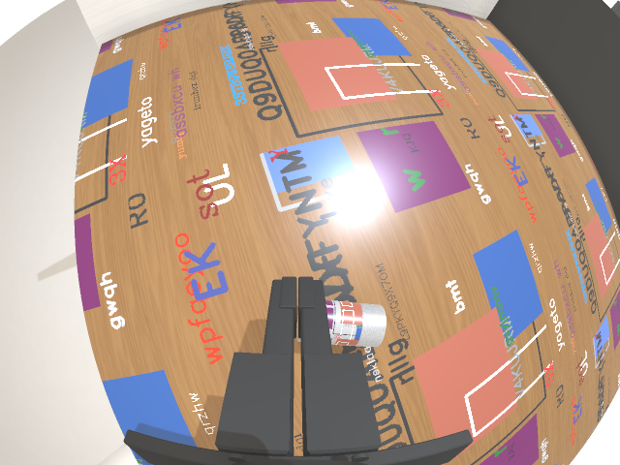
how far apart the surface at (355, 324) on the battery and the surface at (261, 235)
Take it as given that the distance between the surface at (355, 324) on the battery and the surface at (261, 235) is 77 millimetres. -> 77 millimetres.
